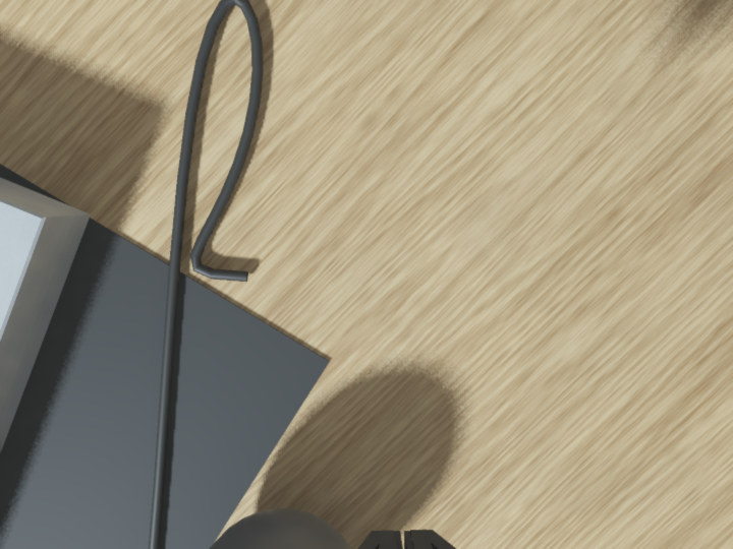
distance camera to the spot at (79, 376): 9.2in
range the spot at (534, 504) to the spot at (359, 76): 7.3in
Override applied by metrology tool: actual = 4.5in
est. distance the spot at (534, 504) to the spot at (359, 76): 4.5in
